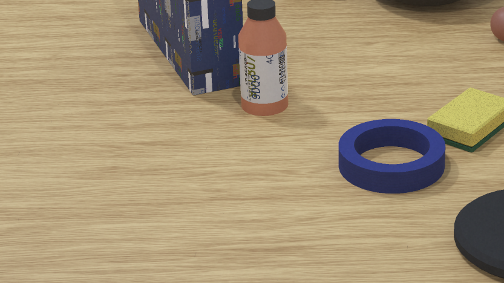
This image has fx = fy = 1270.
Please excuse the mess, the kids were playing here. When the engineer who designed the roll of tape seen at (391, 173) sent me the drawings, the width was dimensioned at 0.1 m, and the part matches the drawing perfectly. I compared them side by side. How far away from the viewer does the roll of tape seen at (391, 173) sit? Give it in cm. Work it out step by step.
Real size = 10.0 cm (your figure)
Endpoints: (339, 156), (445, 156)
Size in the image = 445 - 339 = 106 px
Distance = focal length * real size / size in the image = 1270 * 10.0 / 106 = 119.8 cm
